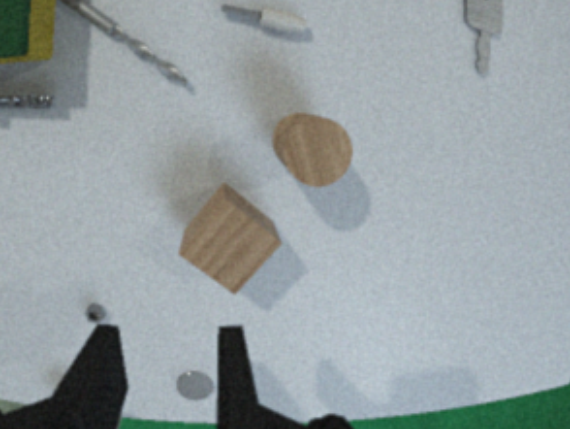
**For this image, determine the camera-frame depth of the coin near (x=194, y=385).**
219mm

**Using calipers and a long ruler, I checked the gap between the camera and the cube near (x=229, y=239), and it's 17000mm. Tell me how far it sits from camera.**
I think there's been a mix-up: it looks like 166mm, not 17000mm.

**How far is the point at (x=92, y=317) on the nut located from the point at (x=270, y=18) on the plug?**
174mm

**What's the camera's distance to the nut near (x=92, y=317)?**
197mm

